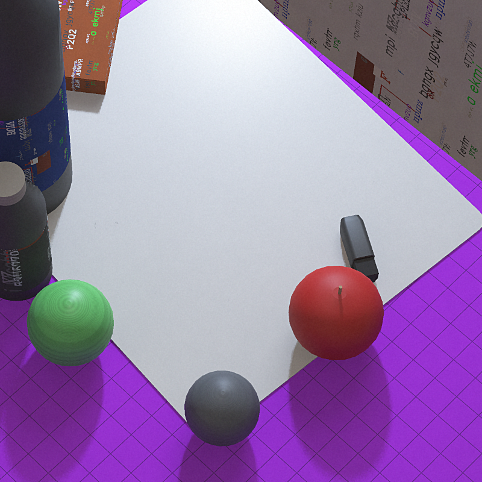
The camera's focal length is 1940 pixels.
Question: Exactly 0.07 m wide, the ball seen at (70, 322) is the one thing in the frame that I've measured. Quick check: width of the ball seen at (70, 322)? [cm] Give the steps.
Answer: Actual size: about 7.0 cm (given)
There's nothing to calculate: the width is 7.0 cm.
